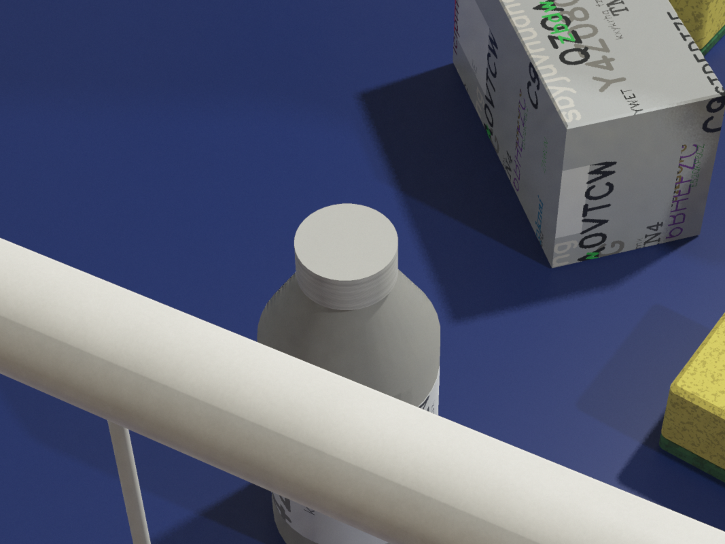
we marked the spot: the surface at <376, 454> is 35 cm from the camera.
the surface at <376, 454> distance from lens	35 cm.
